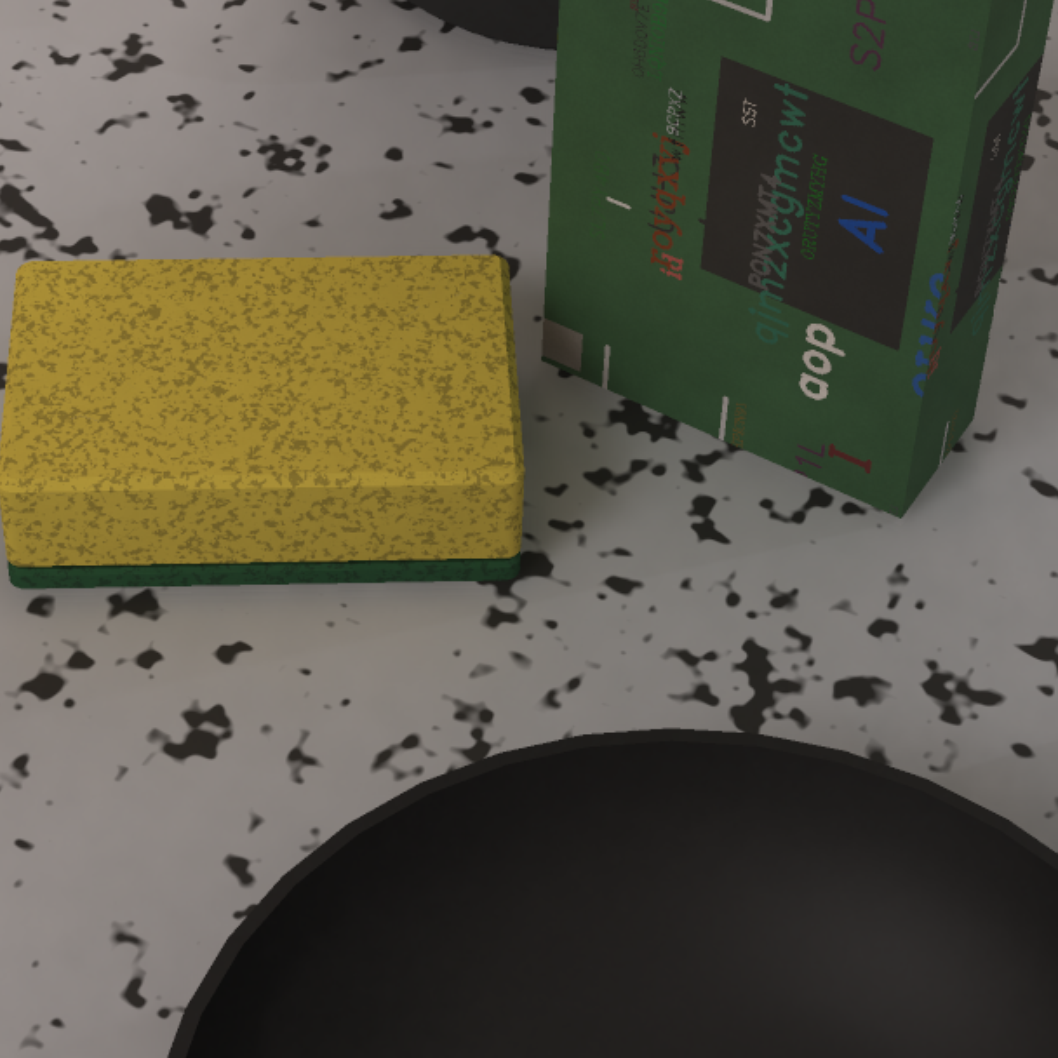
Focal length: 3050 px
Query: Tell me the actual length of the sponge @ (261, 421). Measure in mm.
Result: The overall length of the sponge @ (261, 421) works out to 107 mm.
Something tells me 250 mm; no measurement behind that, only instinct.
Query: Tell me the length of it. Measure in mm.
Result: Along its longest axis, the sponge @ (261, 421) measures 107 mm.
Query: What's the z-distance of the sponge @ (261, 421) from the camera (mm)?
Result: Measured from the camera, the sponge @ (261, 421) is 634 mm away.
